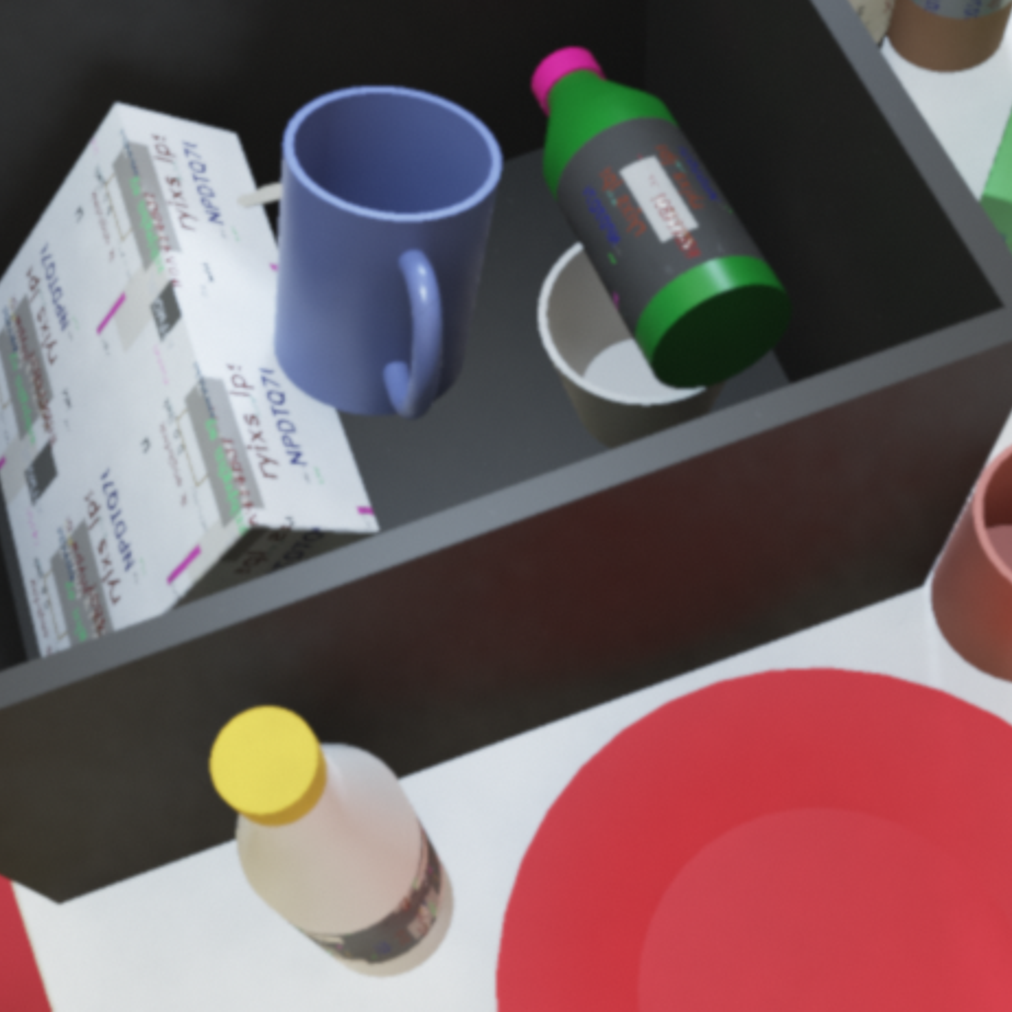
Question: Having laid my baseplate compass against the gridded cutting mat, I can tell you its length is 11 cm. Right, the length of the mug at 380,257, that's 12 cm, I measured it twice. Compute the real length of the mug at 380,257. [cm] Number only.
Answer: 12

